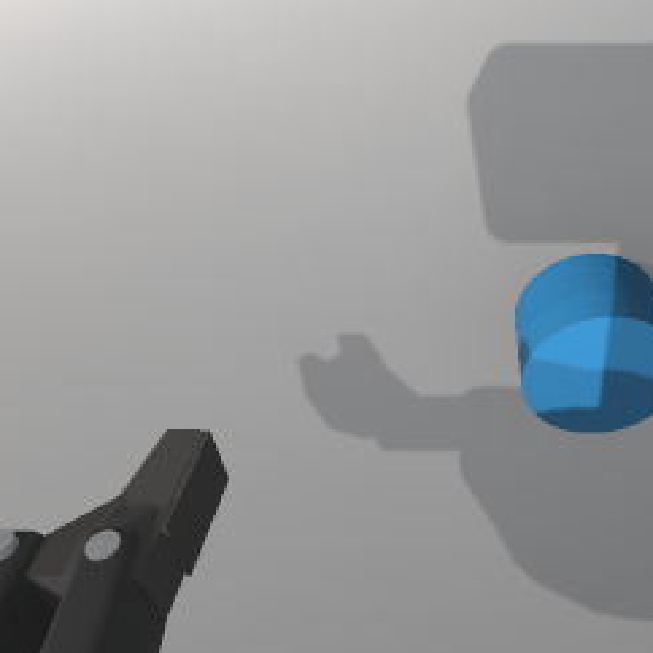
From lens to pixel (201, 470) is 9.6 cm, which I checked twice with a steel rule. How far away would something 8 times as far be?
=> 76.8 cm
